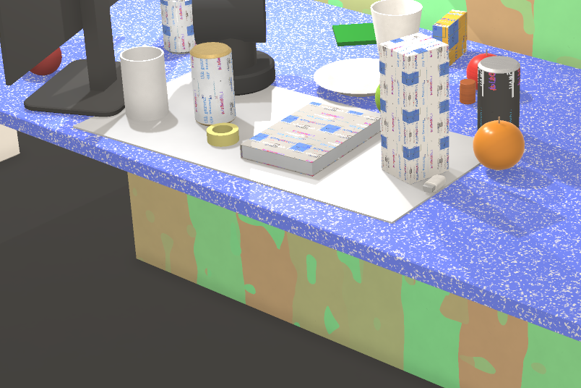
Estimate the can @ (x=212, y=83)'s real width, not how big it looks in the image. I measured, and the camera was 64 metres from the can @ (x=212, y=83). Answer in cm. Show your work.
64 metres can't be right, so I'll go by the picture.
Depth ≈ 240.5 cm
Edge pixels: (192, 85), (233, 82)
Size in the image = sqrt((233 - 192)^2 + (85 - 82)^2) = 41 px
Focal length ≈ 1520 px
Physical size = depth * size in the image / focal length = 240.5 * 41 / 1520 = 6.5 cm
